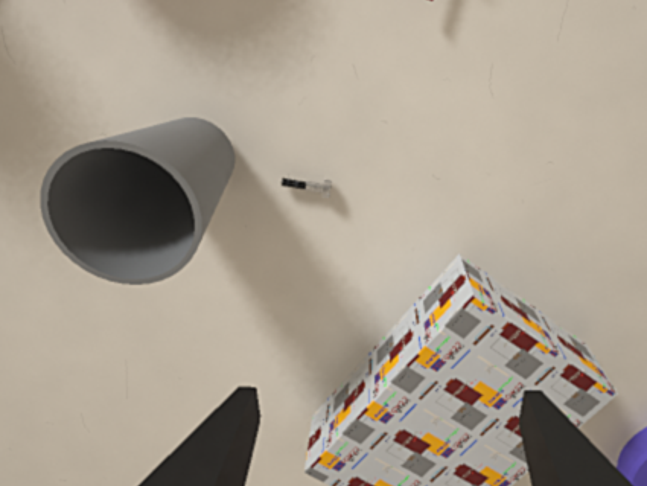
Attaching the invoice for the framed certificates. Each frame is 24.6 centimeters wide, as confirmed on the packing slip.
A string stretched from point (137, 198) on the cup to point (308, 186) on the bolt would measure 9.4 centimeters.
